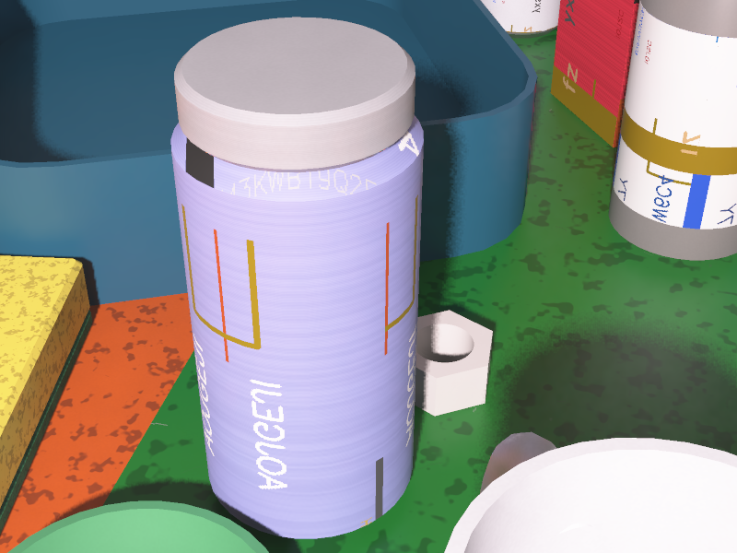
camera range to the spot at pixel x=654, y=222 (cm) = 44.8
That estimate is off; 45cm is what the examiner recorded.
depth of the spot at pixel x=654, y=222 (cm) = 45
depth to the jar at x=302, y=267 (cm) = 27.1
